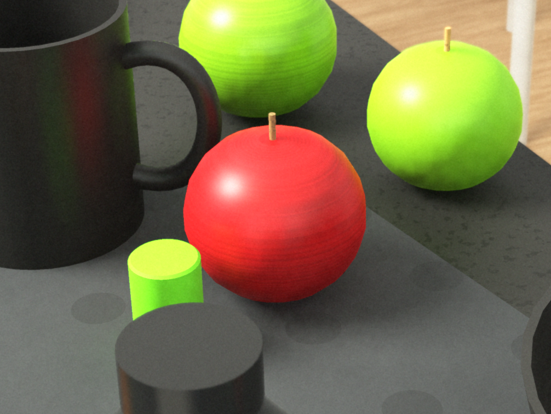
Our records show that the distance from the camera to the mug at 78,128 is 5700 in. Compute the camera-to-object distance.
It looks closer to 21.8 in, so I'd double-check that 5700 in.
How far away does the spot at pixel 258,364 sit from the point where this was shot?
11.5 in
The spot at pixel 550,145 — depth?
77.9 in
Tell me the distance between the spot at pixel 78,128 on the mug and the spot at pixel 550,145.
58.8 in
